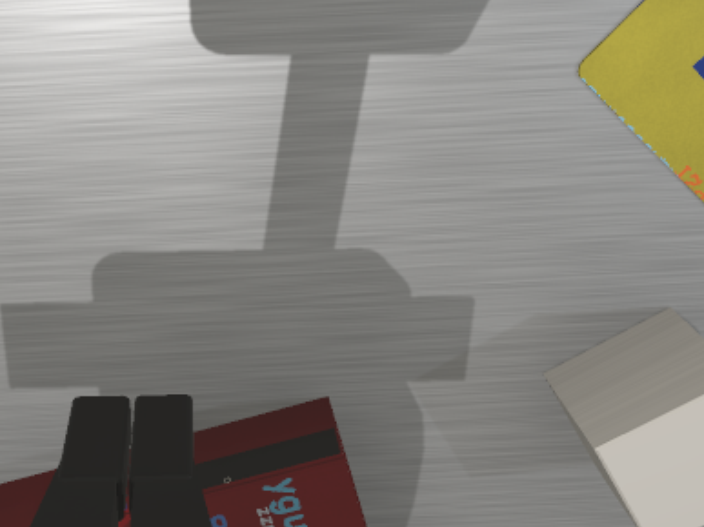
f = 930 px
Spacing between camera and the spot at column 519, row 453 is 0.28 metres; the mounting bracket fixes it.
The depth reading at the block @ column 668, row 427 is 0.236 metres.
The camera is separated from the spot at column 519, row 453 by 0.28 metres.
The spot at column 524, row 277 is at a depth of 0.257 metres.
